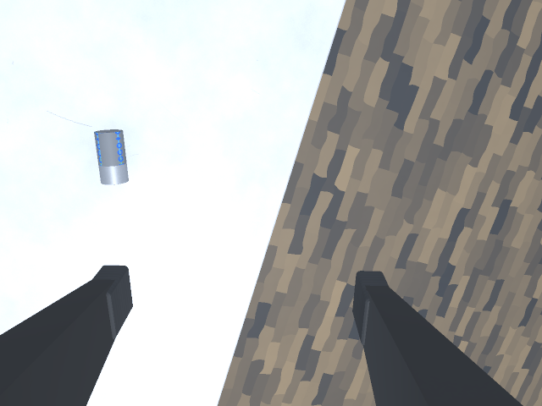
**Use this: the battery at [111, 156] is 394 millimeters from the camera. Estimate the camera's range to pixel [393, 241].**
Approx. 1424 millimeters

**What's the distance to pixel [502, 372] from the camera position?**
Approx. 1729 millimeters

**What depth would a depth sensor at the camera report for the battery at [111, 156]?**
394 millimeters

